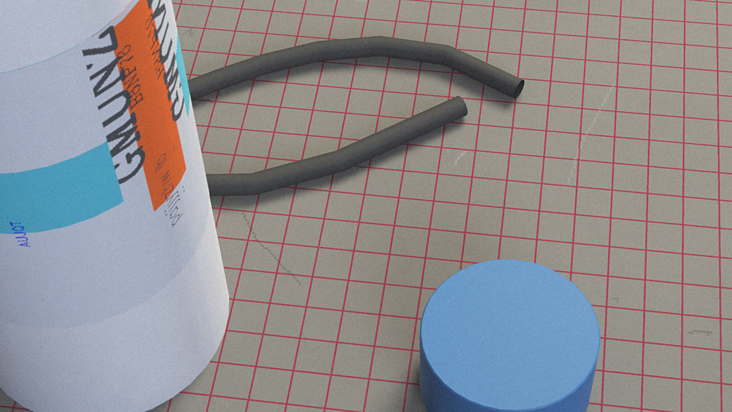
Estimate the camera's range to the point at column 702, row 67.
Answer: Approximately 376 mm
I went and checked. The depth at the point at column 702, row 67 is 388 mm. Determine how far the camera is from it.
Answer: 388 mm
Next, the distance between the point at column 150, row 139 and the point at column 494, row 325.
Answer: Approximately 93 mm
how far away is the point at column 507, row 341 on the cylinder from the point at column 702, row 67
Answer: Approximately 121 mm
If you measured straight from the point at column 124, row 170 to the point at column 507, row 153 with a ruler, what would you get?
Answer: Approximately 136 mm
